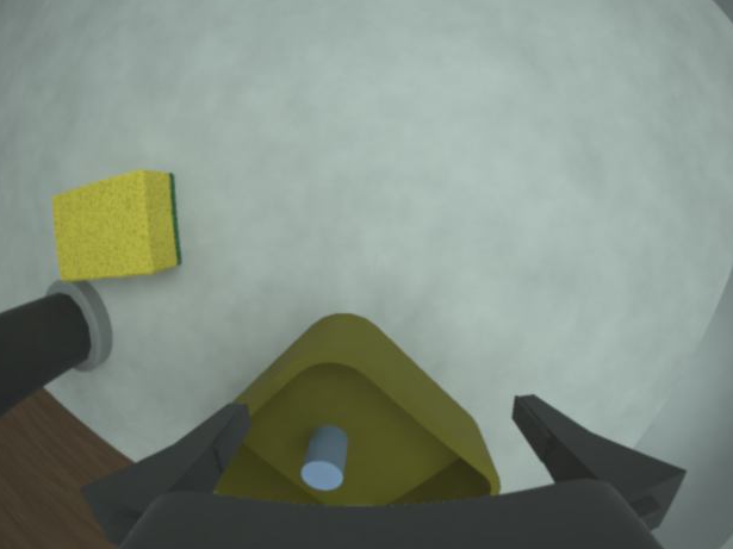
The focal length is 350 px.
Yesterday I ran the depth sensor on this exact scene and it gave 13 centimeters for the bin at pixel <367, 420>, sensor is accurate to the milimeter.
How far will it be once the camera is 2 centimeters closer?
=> 11 centimeters
